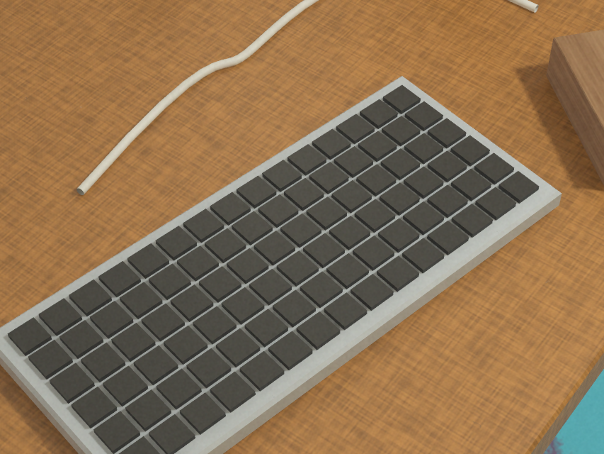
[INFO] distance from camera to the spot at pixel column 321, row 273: 694mm
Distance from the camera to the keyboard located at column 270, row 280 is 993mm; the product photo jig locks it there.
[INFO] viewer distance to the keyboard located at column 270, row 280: 993mm
